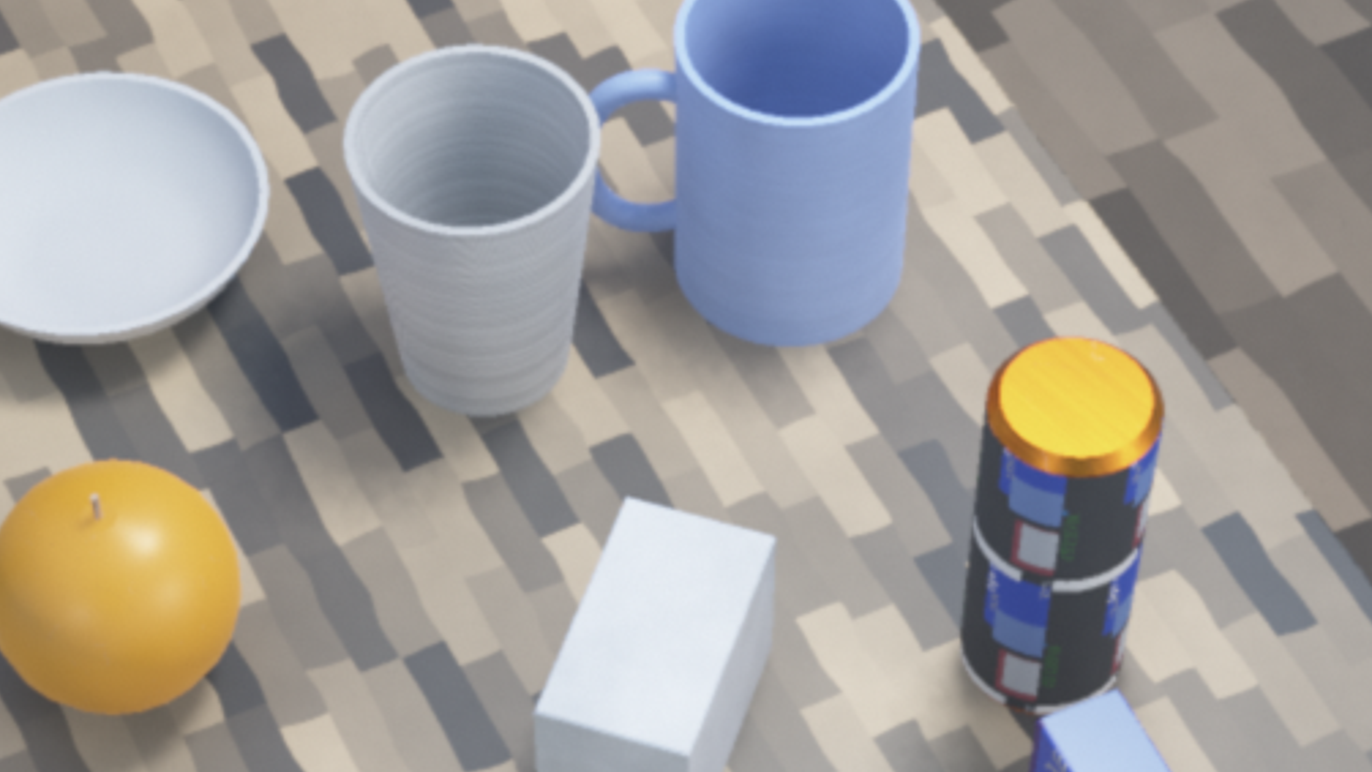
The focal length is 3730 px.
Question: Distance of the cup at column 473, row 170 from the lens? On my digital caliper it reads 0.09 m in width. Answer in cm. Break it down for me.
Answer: Real size = 9.0 cm (from the question)
Edge pixels: (375, 258), (591, 199)
Apparent size = sqrt((591 - 375)**2 + (258 - 199)**2) = 224 px
Depth = focal length * real size / apparent size = 3730 * 9.0 / 224 = 149.9 cm
